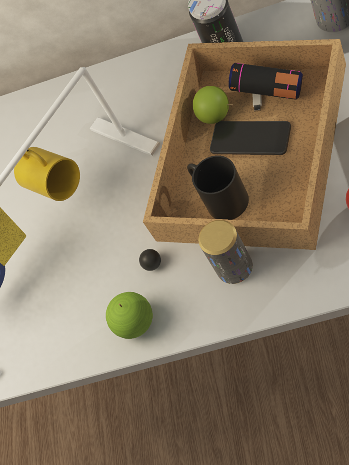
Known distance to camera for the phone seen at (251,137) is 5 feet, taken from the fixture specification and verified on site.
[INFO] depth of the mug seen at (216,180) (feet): 5
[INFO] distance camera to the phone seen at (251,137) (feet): 5
